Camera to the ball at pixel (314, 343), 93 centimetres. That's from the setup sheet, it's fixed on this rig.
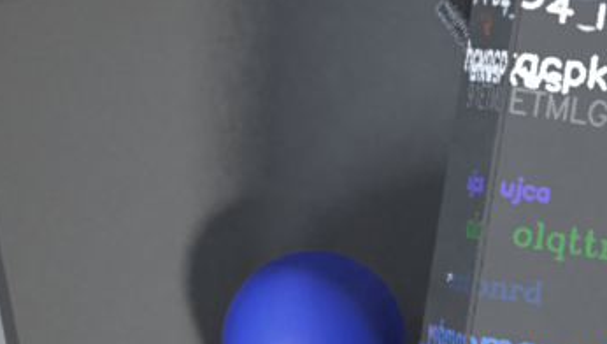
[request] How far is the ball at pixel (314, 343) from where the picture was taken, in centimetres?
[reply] 93 centimetres
